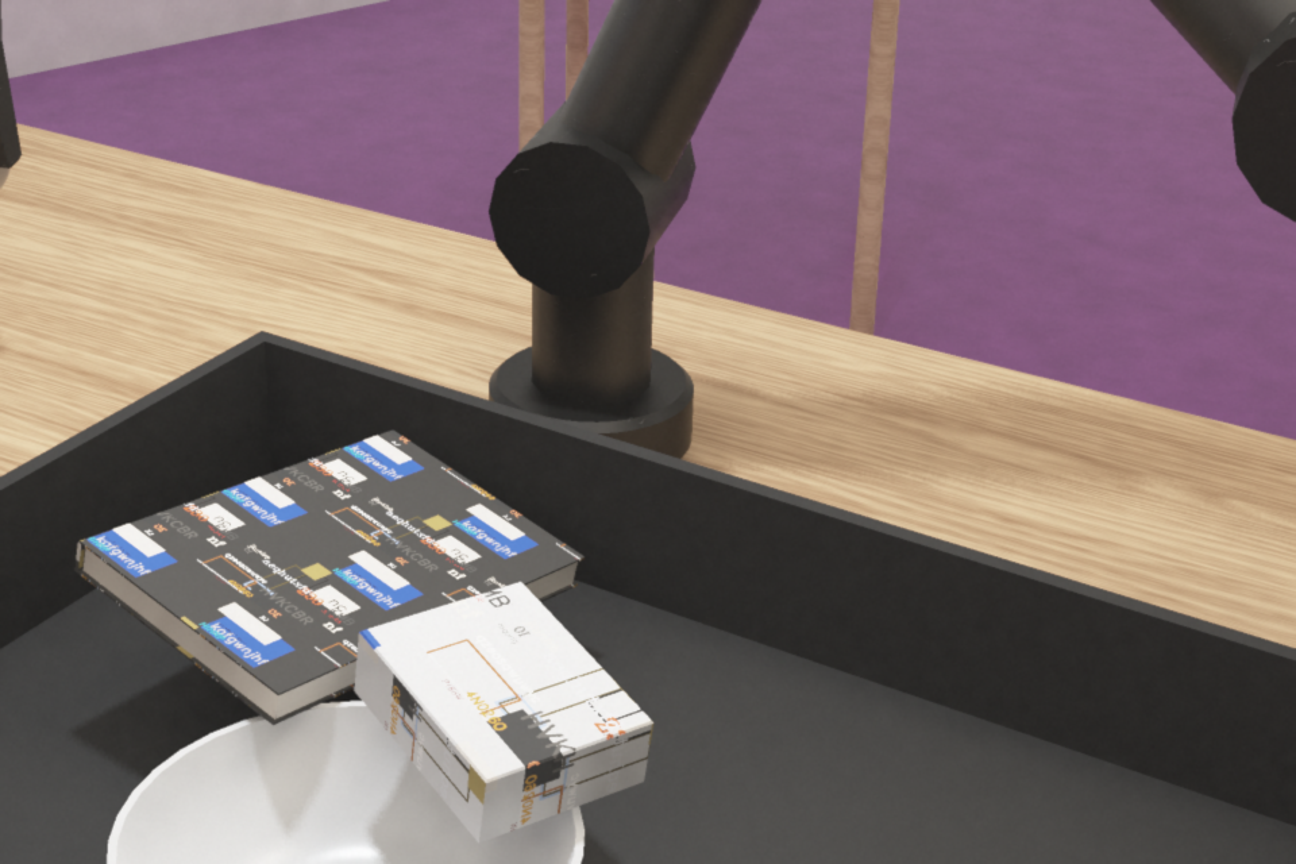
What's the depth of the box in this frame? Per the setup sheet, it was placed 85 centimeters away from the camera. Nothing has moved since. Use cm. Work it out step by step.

Distance from the camera = 85.0 cm (given)
Answer: 85.0 cm
